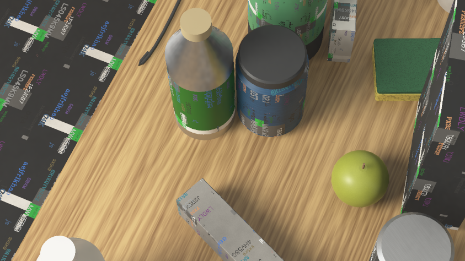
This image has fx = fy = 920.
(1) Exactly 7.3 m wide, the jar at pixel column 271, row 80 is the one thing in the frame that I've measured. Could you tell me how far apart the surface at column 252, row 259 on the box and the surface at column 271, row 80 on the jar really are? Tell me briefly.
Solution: Close to 18.2 cm.
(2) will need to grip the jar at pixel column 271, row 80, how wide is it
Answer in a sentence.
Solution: About 7.3 cm, going by the photo. Is 7.3 m a typo?
